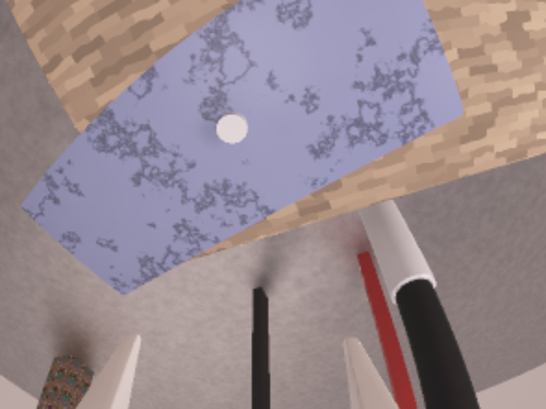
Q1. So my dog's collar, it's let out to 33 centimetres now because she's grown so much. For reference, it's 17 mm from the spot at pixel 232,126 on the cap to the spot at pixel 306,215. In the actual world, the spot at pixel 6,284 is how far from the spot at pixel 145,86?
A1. 249.1 centimetres

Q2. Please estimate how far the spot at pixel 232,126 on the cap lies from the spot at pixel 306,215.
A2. About 17.2 centimetres, going by the photo. Is 17 mm a typo?

